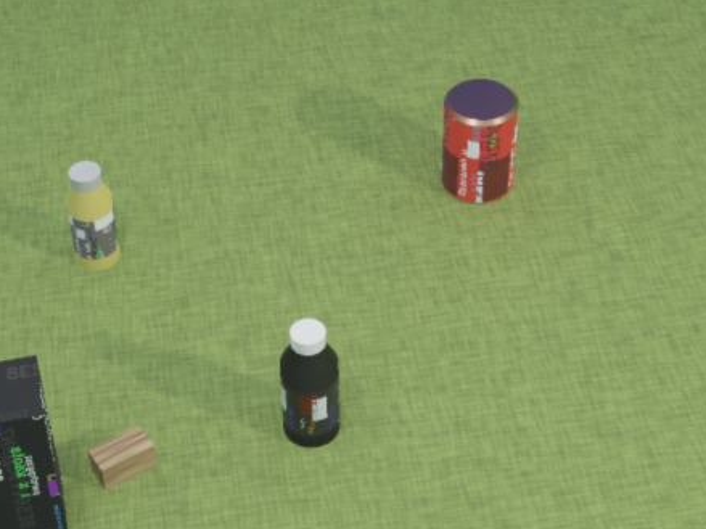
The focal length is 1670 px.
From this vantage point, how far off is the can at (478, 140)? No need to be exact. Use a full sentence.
The can at (478, 140) is at a depth of 5 ft.

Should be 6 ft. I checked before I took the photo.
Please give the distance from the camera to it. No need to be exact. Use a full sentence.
Seen from the camera, the can at (478, 140) lies at a depth of 6 ft.

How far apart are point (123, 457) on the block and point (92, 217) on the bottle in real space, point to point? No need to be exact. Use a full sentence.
The distance from point (123, 457) on the block to point (92, 217) on the bottle is 1 ft.

